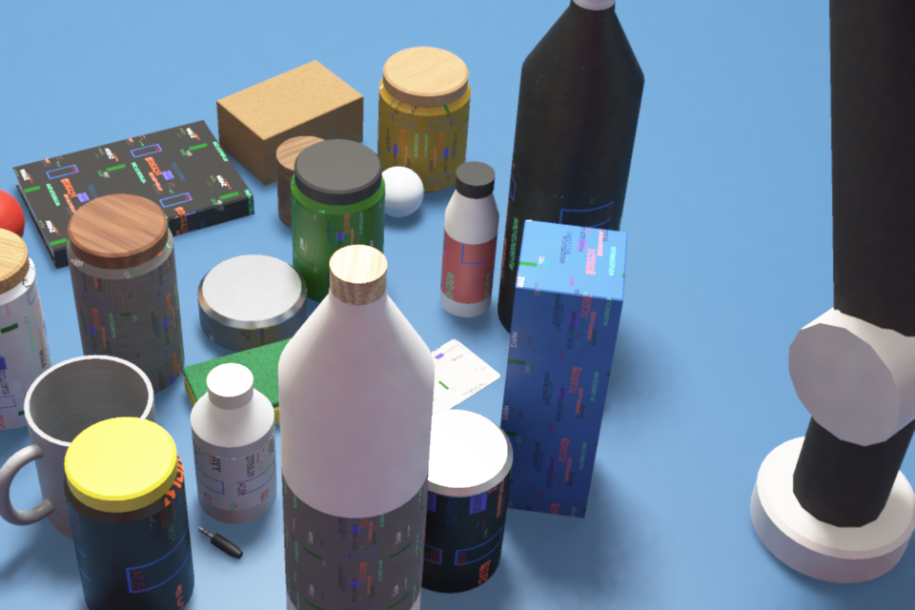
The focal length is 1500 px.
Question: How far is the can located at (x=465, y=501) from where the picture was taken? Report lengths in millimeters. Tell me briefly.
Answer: The depth of the can located at (x=465, y=501) is 947 millimetres.

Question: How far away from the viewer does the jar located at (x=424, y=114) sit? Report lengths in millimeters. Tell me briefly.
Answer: The depth of the jar located at (x=424, y=114) is 1267 millimetres.

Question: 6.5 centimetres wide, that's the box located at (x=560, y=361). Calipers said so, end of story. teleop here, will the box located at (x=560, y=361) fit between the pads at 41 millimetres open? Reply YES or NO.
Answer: NO

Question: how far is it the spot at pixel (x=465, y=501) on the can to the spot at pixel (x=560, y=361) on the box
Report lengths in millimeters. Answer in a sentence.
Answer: The direct distance between the spot at pixel (x=465, y=501) on the can and the spot at pixel (x=560, y=361) on the box works out to 107 millimetres.

